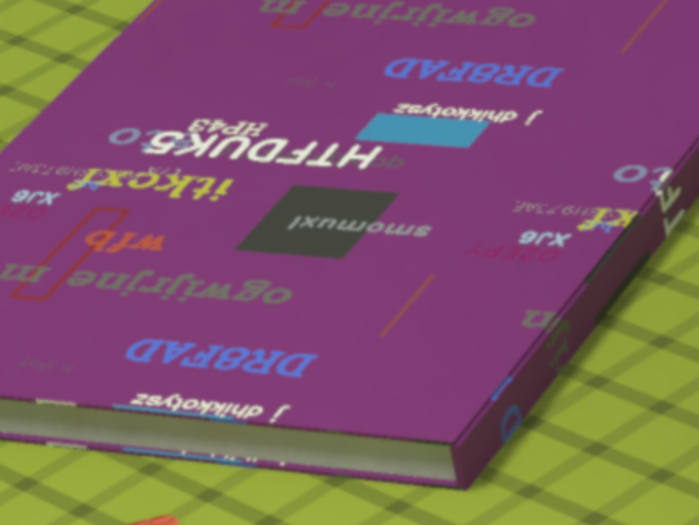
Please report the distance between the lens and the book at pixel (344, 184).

The book at pixel (344, 184) sits 113.1cm from the camera.

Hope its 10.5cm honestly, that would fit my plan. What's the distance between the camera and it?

Measured from the camera, the book at pixel (344, 184) is 113.1cm away.

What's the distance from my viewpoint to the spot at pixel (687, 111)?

The camera sees the spot at pixel (687, 111) at a depth of 113.2cm.

